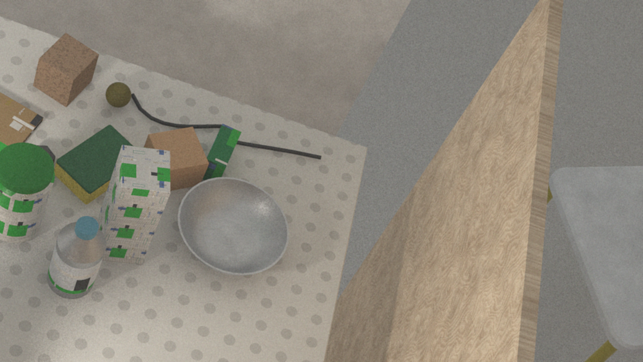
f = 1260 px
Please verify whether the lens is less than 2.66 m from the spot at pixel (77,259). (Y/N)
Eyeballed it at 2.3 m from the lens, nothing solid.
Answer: Y.
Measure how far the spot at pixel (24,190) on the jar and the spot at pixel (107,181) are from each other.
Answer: 0.19 m.
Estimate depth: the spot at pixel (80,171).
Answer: 1.83 m.
